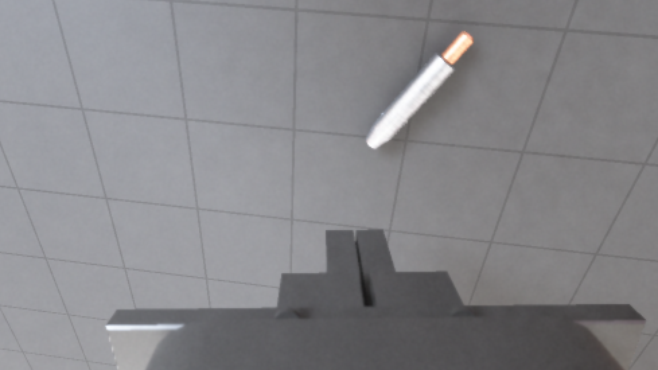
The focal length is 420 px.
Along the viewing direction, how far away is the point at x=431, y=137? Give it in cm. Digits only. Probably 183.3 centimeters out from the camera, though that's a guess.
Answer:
16.9
